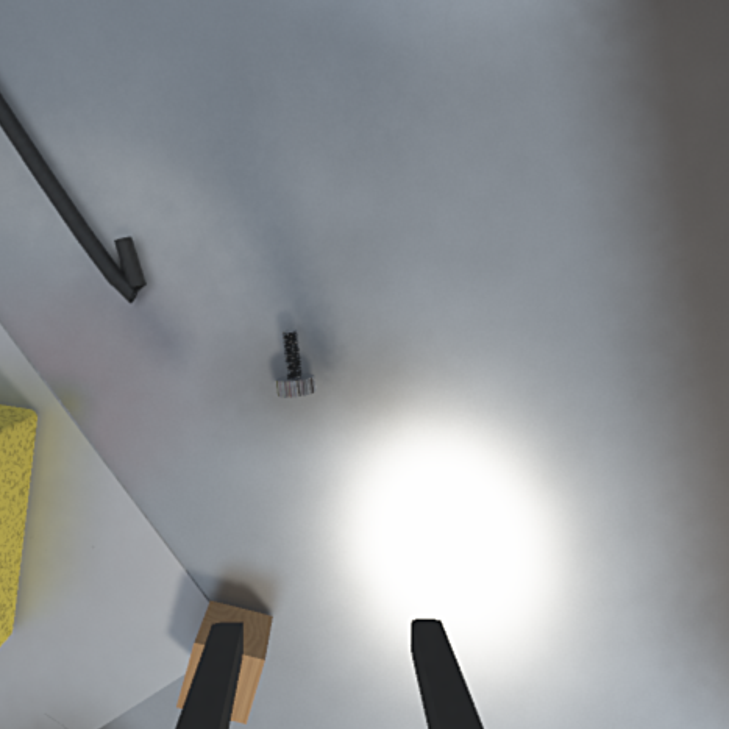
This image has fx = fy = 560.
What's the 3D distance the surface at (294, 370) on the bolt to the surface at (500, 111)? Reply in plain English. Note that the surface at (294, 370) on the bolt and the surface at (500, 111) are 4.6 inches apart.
Straight-line distance, the surface at (294, 370) on the bolt to the surface at (500, 111): 4.6 inches.

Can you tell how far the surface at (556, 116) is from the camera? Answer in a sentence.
Relative to the camera, the surface at (556, 116) sits at a depth of 7.8 inches.

